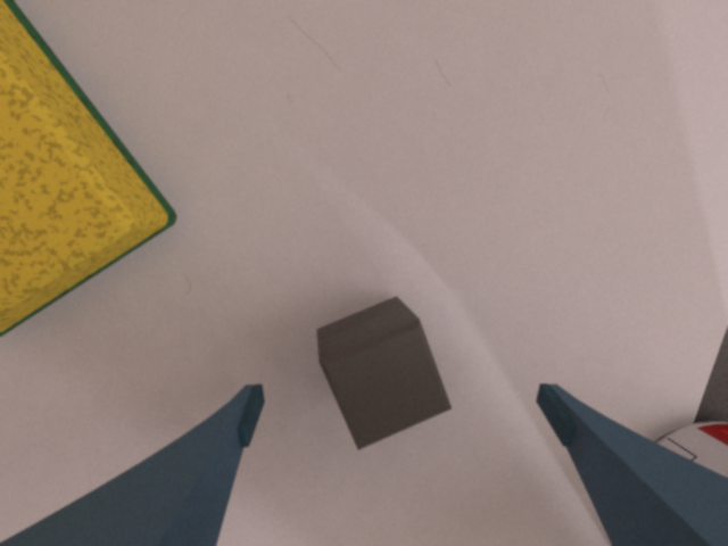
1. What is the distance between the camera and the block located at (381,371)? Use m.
Approx. 0.092 m.
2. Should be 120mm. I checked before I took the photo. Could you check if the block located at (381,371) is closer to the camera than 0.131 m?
Yes.
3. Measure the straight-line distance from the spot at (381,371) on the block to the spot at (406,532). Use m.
Approx. 0.109 m.
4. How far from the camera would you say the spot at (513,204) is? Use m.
Approx. 0.154 m.
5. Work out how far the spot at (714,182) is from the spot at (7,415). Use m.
Approx. 0.311 m.
